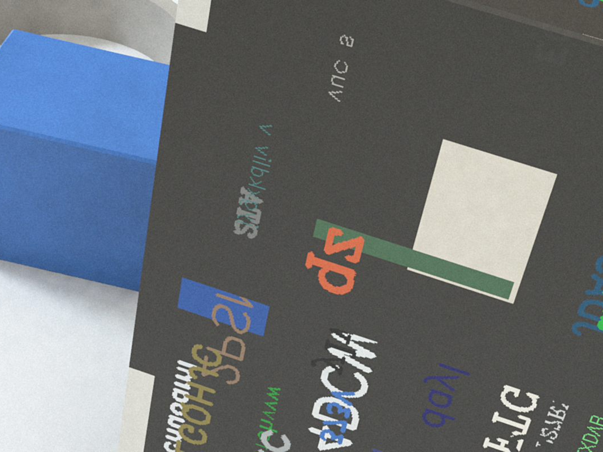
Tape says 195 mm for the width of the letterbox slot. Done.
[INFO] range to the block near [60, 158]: 394 mm
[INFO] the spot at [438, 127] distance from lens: 247 mm
